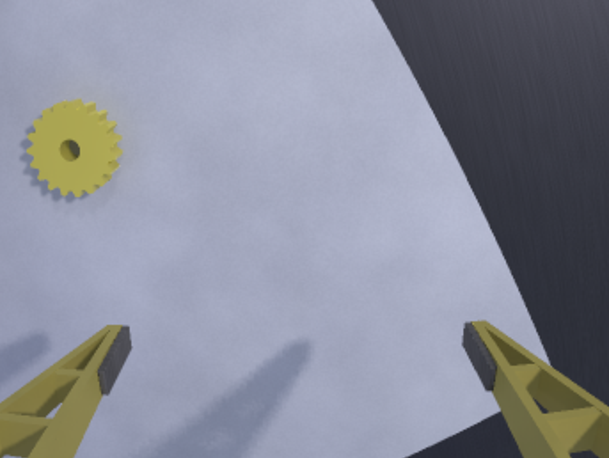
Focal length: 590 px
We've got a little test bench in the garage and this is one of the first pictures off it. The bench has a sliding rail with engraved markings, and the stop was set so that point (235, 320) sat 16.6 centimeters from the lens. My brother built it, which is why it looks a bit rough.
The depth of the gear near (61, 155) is 14.2 centimeters.
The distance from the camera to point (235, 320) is 16.6 centimeters.
